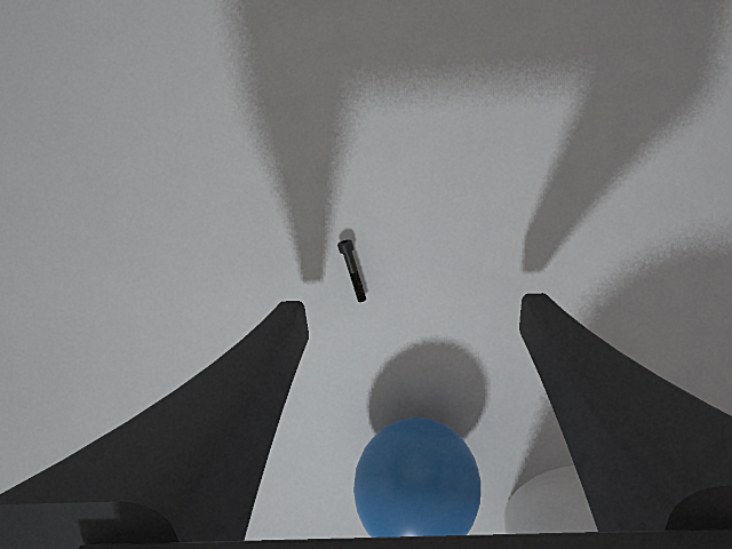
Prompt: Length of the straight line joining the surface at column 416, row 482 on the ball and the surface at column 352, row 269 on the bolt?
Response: ~66 millimetres

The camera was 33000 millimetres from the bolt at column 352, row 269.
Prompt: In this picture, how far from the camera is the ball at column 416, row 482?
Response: ~121 millimetres

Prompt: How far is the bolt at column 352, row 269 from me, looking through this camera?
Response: It looks closer to 129 millimetres, so I'd double-check that 33000 millimetres.

